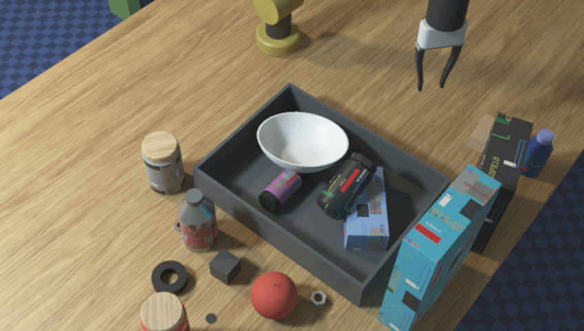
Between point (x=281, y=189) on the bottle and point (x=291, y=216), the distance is 58 mm.
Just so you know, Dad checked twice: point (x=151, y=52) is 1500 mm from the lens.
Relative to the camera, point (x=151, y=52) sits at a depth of 1500 mm.
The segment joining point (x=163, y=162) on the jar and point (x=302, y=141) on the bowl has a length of 288 mm.
